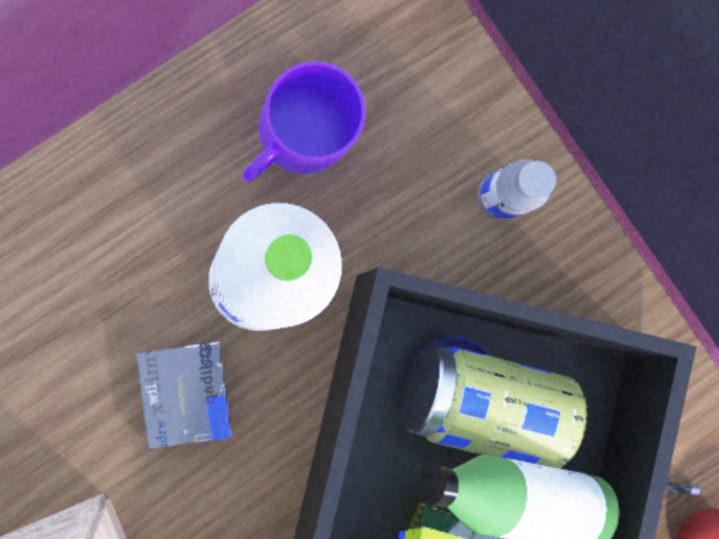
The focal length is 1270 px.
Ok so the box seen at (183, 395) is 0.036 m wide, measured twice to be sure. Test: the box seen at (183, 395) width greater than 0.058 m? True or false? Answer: False
